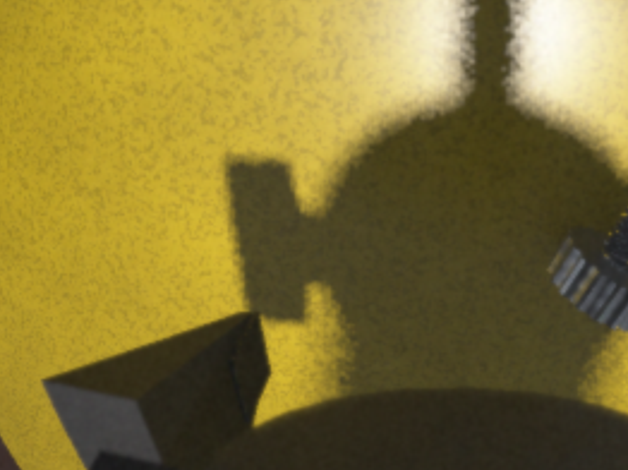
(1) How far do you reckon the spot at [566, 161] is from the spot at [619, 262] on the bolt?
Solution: Roughly 0.028 metres.
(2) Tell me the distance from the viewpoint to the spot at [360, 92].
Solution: It's roughly 0.139 metres from the lens.
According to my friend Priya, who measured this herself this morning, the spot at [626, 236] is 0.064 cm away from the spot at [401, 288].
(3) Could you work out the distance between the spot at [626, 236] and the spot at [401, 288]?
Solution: It looks closer to 0.064 metres, so I'd double-check that 0.064 cm.
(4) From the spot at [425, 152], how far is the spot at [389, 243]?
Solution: Estimated: 0.028 metres.
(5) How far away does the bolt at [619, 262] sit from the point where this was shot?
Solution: Roughly 0.119 metres from the viewpoint.
